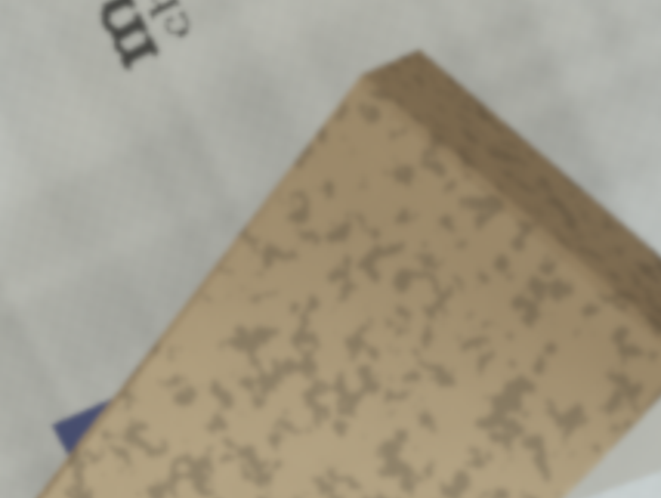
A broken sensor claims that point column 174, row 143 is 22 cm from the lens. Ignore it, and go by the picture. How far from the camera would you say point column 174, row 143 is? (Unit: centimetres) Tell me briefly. Estimated at 16.4 cm.
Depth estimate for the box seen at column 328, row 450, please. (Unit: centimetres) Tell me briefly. 13.9 cm or so.
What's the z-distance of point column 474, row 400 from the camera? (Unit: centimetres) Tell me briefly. Approximately 13.4 cm.
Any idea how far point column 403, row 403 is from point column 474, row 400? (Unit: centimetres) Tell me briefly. About 0.7 cm apart.
